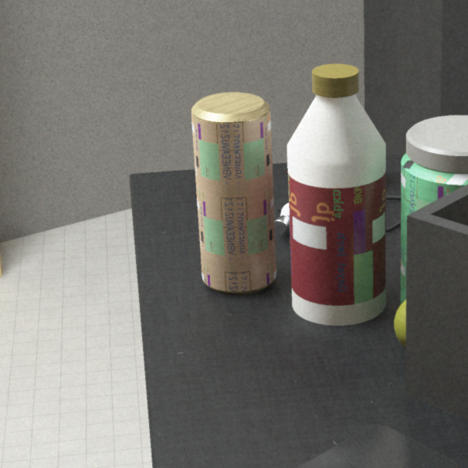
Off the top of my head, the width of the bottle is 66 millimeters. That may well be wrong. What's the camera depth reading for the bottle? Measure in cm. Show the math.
Actual span ≈ 6.3 cm
Endpoints: (289, 195), (385, 195)
Span in the image = 385 - 289 = 96 px
Focal length ≈ 1370 px
Distance from the camera = focal length * actual span / span in the image = 1370 * 6.3 / 96 = 89.9 cm
